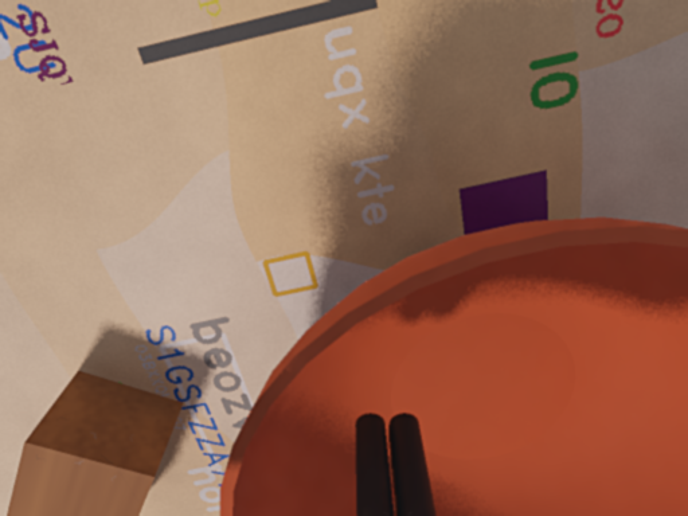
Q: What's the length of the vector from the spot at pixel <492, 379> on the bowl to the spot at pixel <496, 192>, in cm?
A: Approximately 6.4 cm.
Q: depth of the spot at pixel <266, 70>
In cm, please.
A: Approximately 11.6 cm.
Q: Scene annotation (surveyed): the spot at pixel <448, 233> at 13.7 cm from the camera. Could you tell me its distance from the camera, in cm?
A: 13.7 cm.
